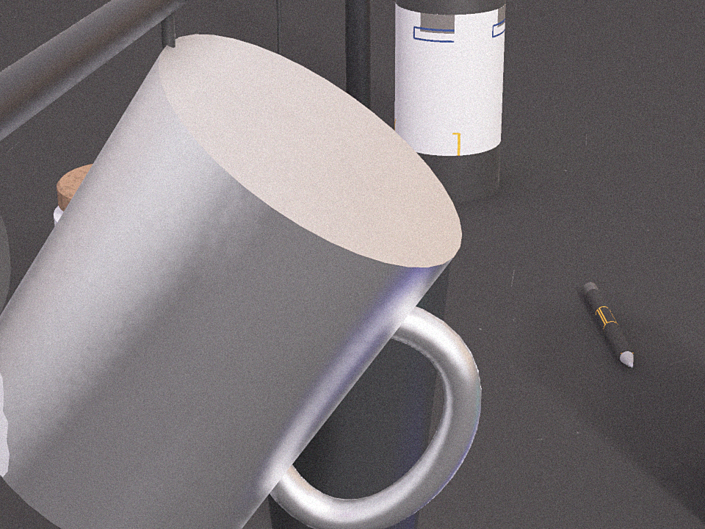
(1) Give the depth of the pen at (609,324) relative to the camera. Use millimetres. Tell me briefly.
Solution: Depth: 977 millimetres.
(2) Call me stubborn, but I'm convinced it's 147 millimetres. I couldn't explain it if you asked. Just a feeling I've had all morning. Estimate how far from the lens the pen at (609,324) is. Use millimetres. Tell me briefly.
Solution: It's roughly 977 millimetres from the lens.
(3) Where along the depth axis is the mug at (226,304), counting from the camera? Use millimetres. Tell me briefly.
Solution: The camera is 344 millimetres from the mug at (226,304).
